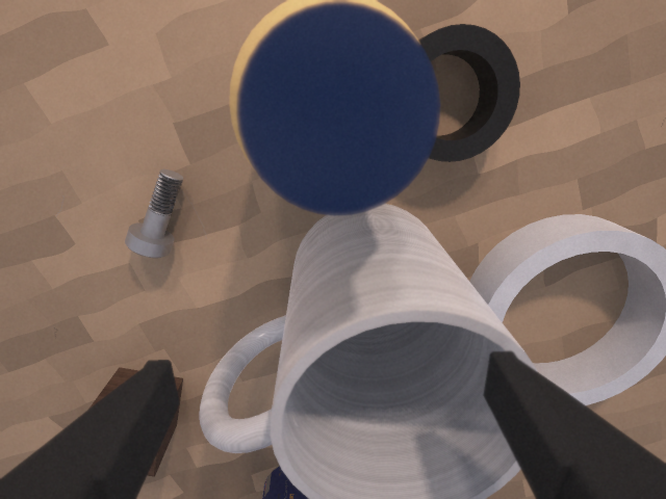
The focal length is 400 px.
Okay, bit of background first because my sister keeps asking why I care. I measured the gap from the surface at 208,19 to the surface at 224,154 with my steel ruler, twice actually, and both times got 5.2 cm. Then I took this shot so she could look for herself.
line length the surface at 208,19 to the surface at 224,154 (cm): 5.2
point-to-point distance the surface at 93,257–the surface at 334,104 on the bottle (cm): 17.7
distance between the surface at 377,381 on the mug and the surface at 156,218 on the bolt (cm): 11.8
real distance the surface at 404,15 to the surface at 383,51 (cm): 12.2
